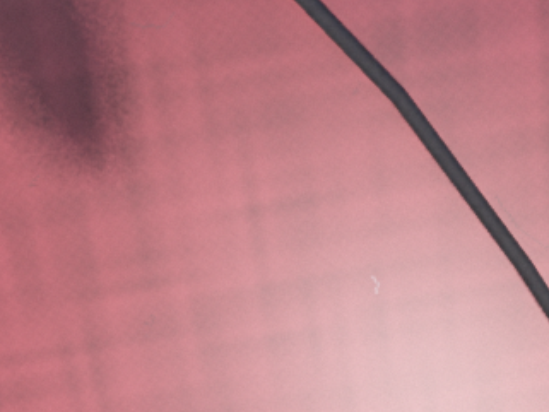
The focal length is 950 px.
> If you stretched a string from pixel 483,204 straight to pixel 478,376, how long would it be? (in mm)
38 mm
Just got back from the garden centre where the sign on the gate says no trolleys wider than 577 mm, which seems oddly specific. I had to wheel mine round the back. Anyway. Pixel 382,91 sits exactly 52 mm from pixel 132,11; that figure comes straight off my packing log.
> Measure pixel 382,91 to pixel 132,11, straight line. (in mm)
52 mm
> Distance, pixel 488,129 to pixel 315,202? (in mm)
38 mm
